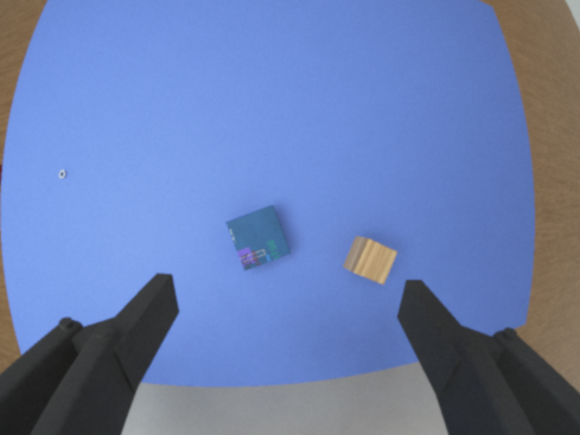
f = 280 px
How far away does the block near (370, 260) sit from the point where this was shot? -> about 376mm
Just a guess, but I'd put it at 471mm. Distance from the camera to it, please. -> about 376mm
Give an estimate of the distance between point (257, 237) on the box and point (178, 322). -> about 189mm
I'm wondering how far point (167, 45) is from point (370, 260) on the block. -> about 477mm
